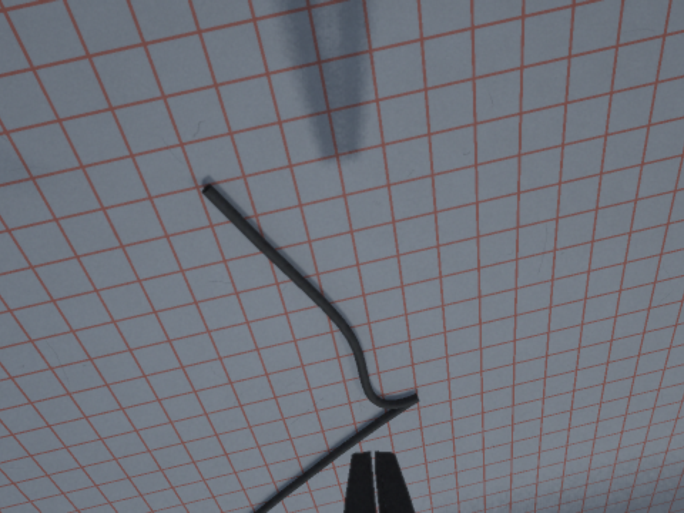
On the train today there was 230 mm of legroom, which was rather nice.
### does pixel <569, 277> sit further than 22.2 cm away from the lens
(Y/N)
N.

